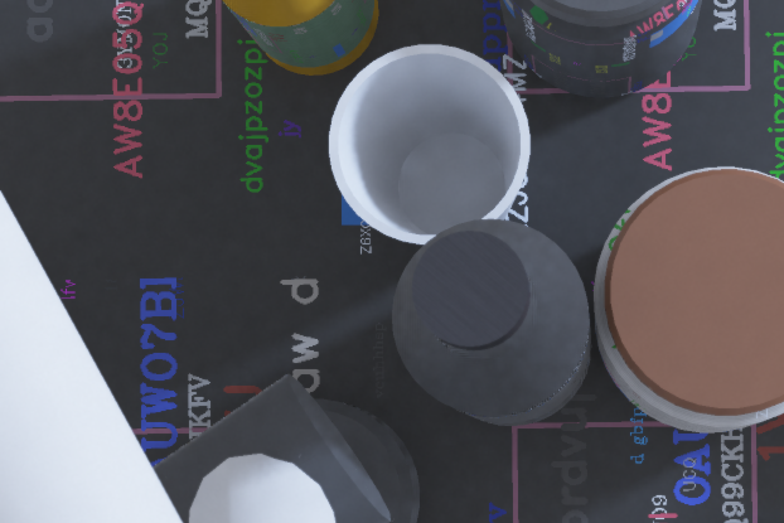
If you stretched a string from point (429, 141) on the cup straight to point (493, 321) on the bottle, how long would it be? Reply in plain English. Around 24.5 cm.
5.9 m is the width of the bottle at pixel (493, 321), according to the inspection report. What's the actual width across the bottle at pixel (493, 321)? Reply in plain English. About 5.9 cm, going by the photo. Is 5.9 m a typo?
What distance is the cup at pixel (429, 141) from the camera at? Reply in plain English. I'd estimate 74.4 cm.
